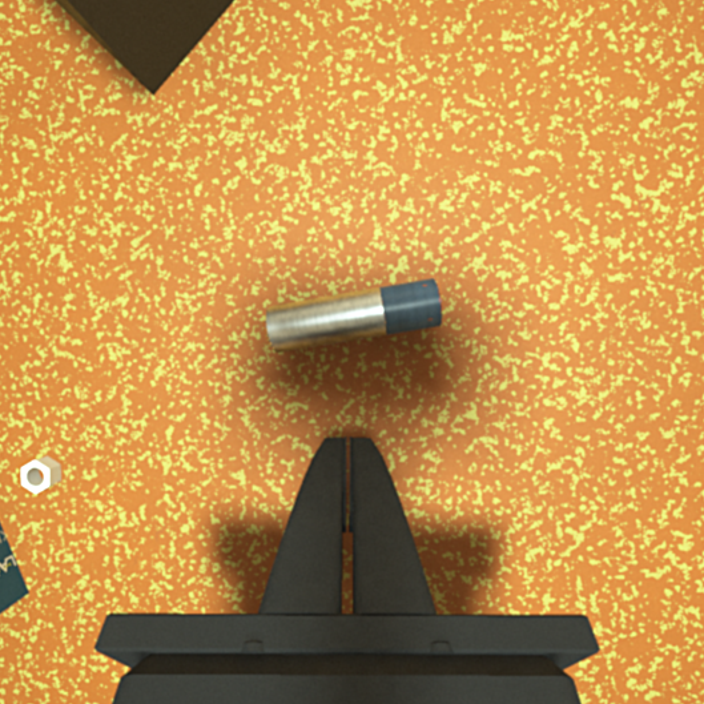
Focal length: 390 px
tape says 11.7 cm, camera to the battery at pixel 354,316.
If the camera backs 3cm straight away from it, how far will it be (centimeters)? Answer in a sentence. It works out to 14.7cm.
